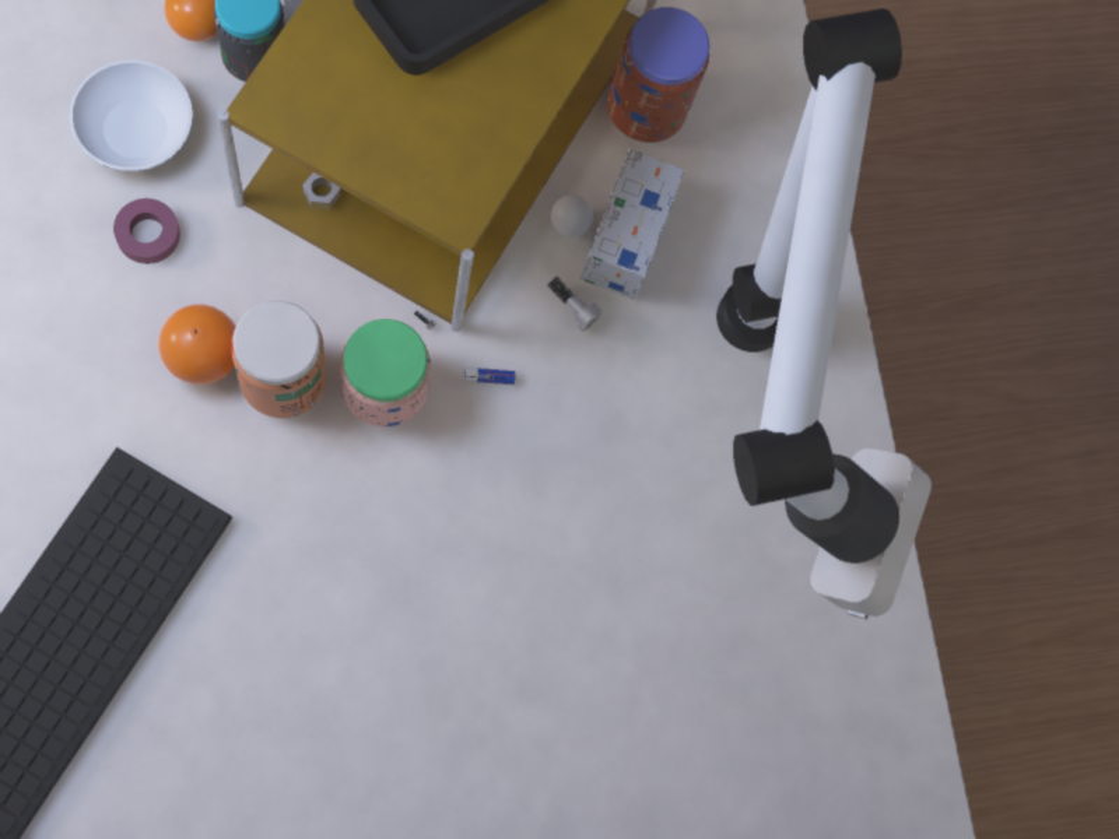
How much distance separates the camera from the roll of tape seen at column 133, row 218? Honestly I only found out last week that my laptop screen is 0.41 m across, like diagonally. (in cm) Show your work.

True size ~ 6.4 cm
Edge pixels: (113, 231), (179, 231)
Size in pixels = 179 - 113 = 66 px
Focal length ~ 1680 px
Depth = focal length * true size / size in pixels = 1680 * 6.4 / 66 = 162.9 cm
